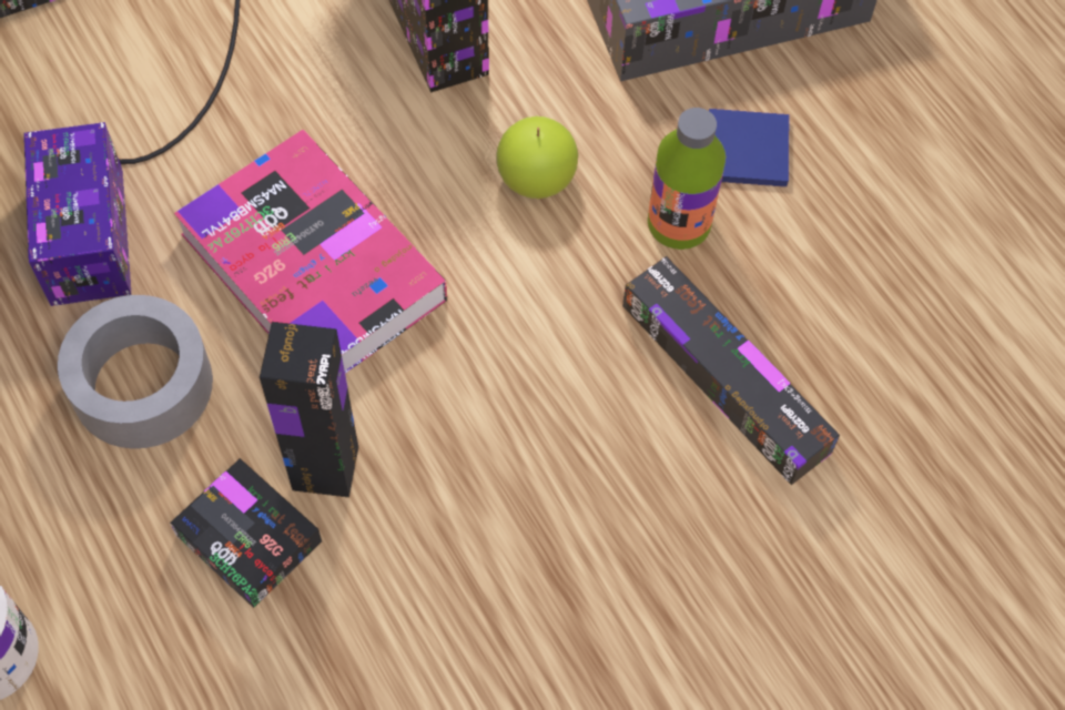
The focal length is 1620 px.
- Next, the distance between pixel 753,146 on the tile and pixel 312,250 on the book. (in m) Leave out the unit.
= 0.39
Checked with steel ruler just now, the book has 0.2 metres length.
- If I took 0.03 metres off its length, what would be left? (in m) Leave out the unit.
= 0.17
